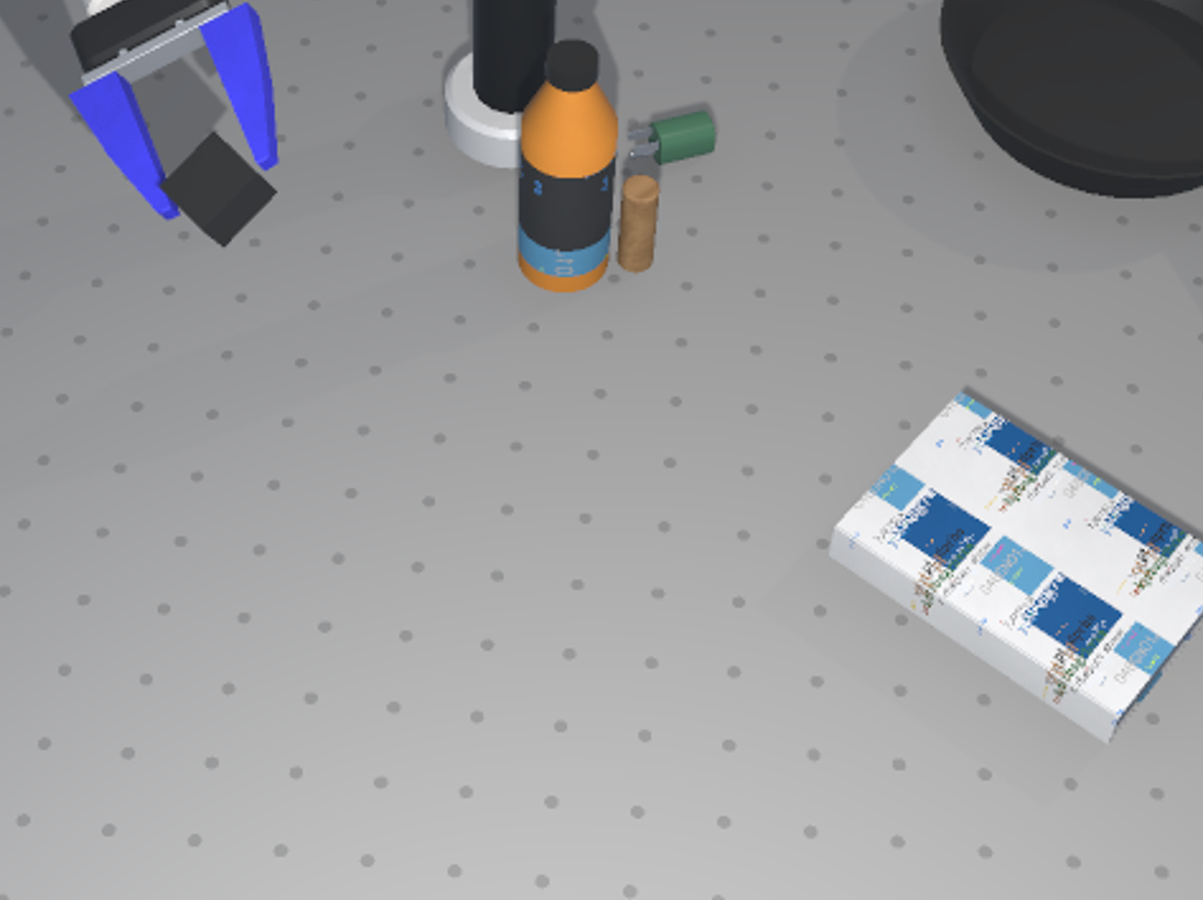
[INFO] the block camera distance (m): 1.2
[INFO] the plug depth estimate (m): 1.5
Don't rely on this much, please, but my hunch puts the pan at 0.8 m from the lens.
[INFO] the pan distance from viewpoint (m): 1.6
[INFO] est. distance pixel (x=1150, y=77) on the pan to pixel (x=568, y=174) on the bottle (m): 0.4
